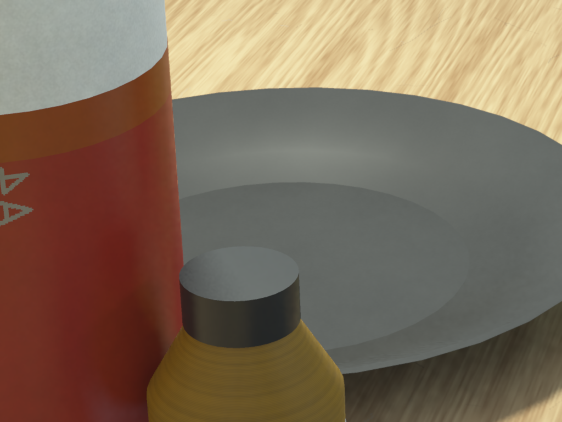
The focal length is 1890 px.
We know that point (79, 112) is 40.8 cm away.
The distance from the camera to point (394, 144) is 69.8 cm.
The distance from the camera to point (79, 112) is 40.8 cm.
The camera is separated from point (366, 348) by 57.3 cm.
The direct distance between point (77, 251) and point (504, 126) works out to 29.7 cm.
